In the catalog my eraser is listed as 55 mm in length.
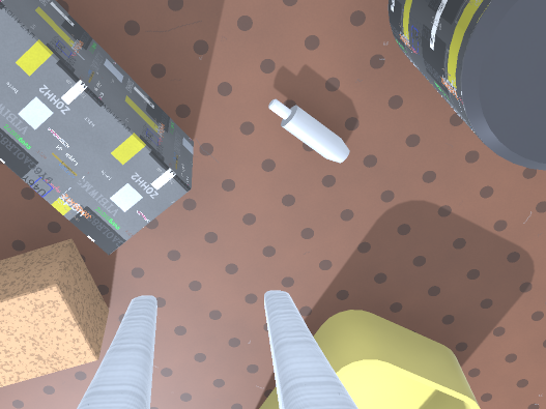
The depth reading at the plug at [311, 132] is 329 mm.
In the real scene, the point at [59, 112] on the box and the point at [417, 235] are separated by 201 mm, point to point.
